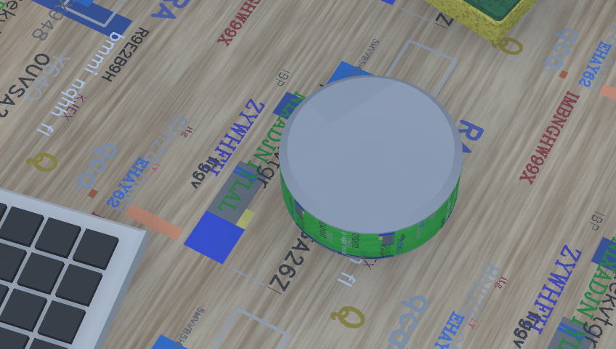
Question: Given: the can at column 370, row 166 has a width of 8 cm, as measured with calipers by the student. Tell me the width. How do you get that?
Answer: Actual size = 8.0 cm (given)
Answer: 8.0 cm
